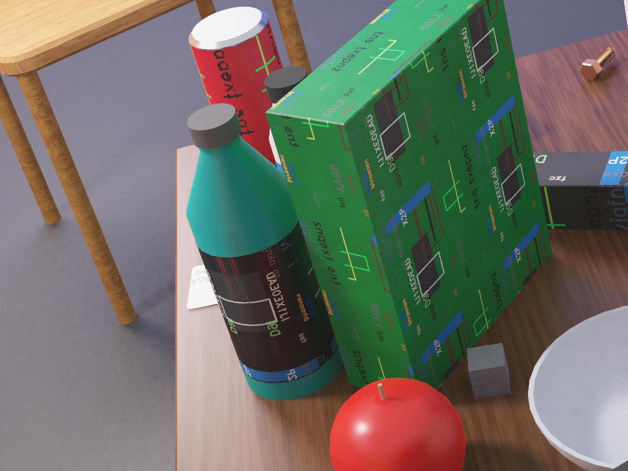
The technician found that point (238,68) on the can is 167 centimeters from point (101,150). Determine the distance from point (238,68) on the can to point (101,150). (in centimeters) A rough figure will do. 167 centimeters
